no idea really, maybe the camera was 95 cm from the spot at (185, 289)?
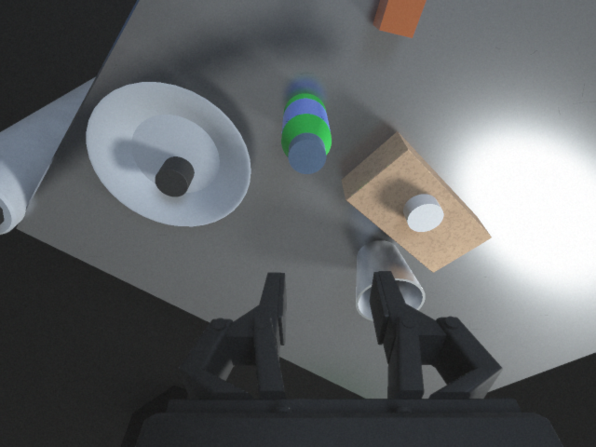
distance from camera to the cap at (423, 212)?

33.5 cm

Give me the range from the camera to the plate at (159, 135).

34.2 cm

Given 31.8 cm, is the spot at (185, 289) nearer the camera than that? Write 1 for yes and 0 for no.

0

